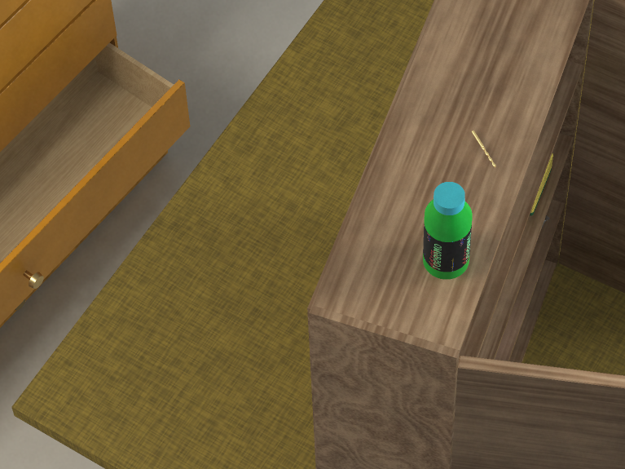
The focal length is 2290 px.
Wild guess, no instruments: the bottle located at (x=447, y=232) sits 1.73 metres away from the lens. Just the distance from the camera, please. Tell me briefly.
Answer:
2.21 metres from the camera.
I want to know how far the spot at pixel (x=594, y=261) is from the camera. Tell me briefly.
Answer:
2.94 metres, roughly.
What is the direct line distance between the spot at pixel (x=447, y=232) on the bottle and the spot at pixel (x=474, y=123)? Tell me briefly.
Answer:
Estimated: 0.21 metres.
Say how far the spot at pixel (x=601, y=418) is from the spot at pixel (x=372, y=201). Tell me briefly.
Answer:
Approximately 0.32 metres.
